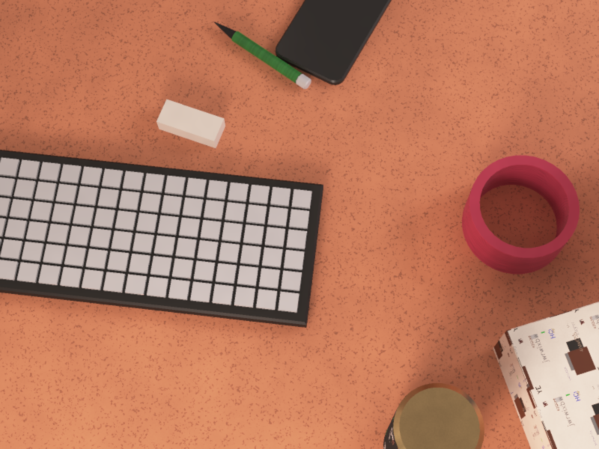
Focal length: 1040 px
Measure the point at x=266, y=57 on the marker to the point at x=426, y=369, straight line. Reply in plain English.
It's about 0.325 m.
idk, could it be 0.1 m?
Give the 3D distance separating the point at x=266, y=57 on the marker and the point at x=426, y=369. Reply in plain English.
I get 0.325 m.
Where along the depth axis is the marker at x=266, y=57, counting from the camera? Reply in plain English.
Depth: 0.973 m.
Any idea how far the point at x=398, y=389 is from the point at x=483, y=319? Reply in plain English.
Estimated: 0.096 m.
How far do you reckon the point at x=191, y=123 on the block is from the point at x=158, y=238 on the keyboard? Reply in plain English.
About 0.113 m, straight-line.
